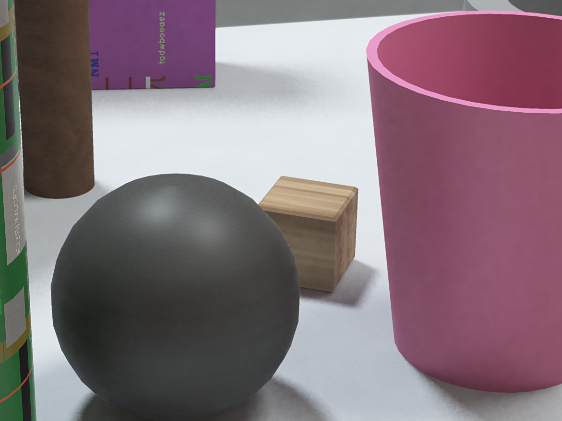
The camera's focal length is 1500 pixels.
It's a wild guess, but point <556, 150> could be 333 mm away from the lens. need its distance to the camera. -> 382 mm
